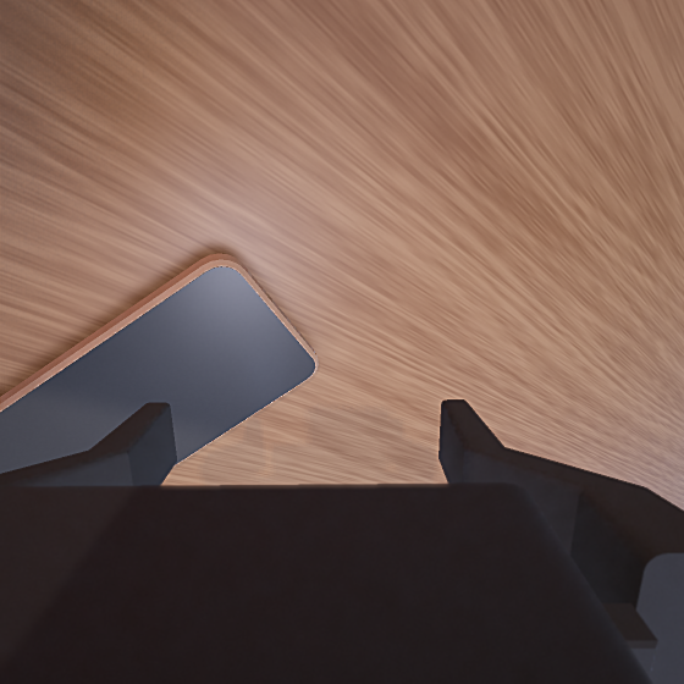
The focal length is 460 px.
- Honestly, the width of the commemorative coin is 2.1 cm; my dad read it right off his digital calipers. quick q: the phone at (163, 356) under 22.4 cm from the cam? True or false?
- true
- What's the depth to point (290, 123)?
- 15.2 cm
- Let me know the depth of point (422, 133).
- 16.9 cm
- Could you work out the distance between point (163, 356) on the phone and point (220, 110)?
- 9.2 cm
